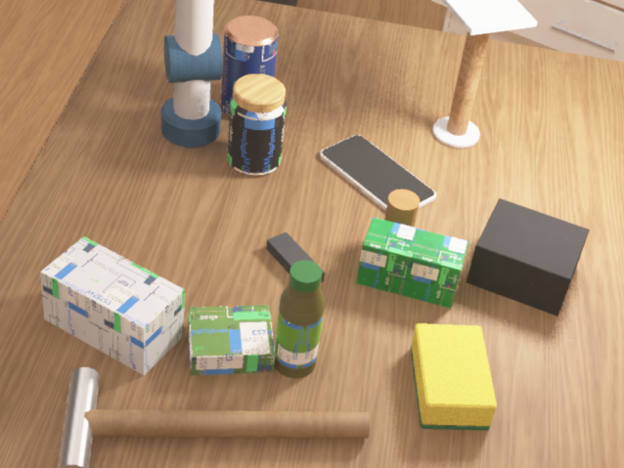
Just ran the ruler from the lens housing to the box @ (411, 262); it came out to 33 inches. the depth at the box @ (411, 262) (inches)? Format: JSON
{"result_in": 33}
